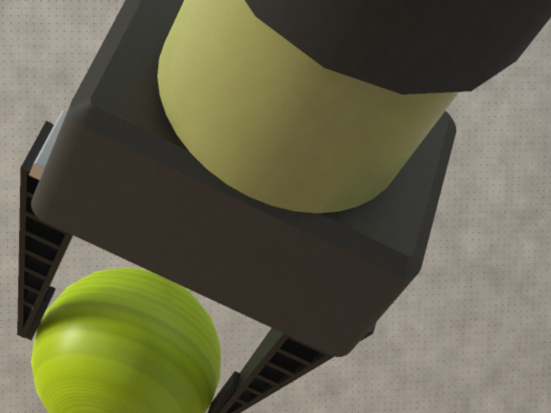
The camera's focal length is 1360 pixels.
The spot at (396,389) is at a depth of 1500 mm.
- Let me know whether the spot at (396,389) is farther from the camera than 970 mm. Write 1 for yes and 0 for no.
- 1
